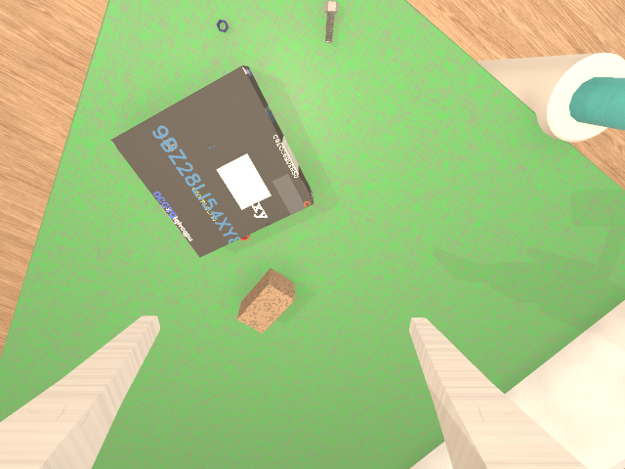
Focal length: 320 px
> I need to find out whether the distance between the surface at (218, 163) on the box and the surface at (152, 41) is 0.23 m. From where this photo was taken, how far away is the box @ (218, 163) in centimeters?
33.4 centimetres
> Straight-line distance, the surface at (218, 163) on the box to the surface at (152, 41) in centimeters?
13.5 centimetres
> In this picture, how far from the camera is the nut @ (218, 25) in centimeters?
31.4 centimetres
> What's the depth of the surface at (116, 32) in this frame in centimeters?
31.7 centimetres
